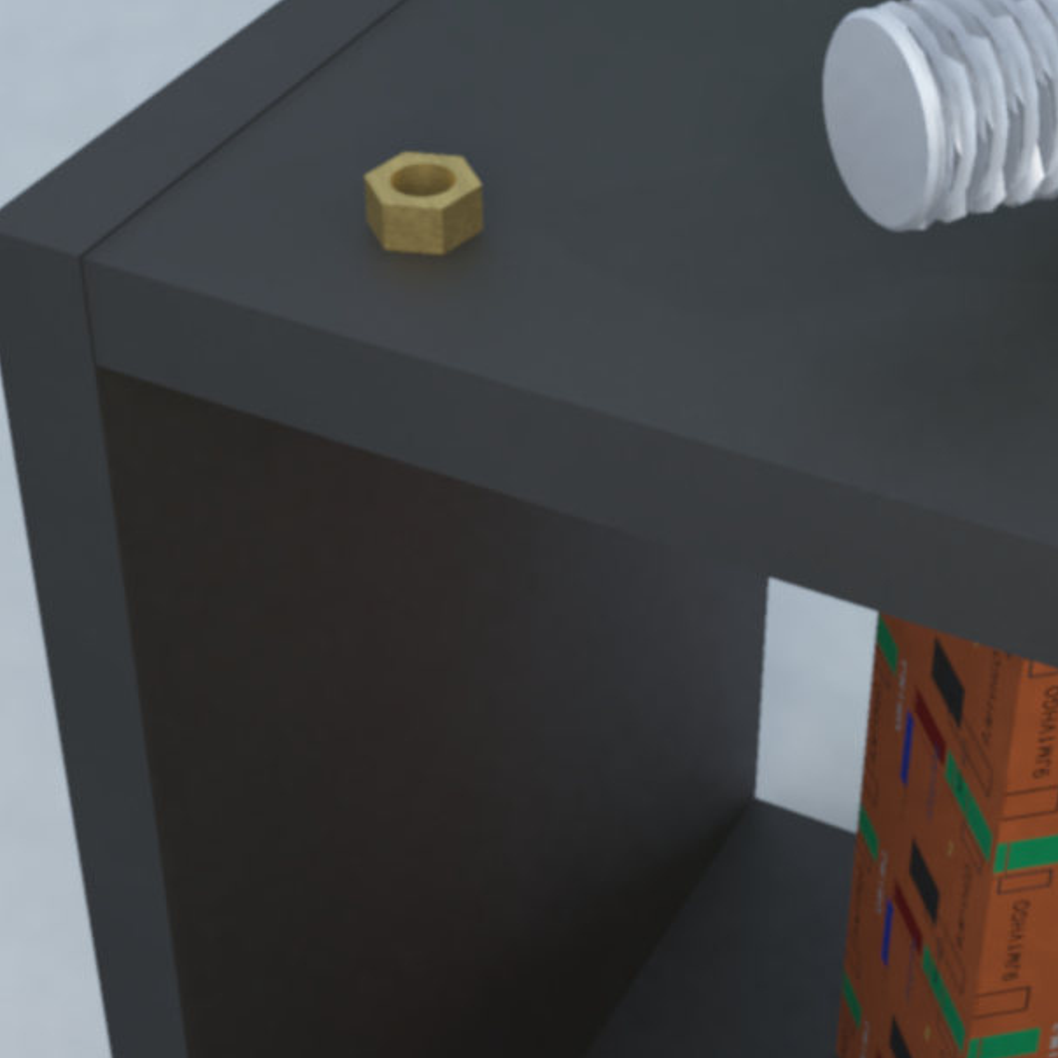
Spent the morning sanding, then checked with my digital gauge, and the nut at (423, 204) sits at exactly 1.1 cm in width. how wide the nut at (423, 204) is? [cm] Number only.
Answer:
1.1
